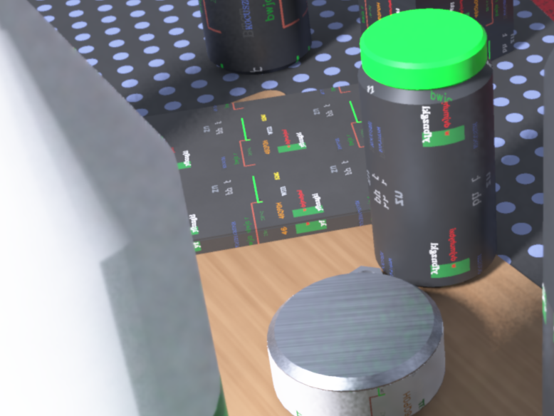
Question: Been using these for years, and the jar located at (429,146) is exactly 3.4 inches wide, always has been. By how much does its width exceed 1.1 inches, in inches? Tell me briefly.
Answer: That would be 2.3 inches.

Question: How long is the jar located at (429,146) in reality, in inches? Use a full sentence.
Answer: The overall length of the jar located at (429,146) works out to 7.6 inches.

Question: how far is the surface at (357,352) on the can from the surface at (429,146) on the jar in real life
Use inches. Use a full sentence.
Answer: As the crow flies, the surface at (429,146) on the jar to the surface at (357,352) on the can is 5.5 inches.

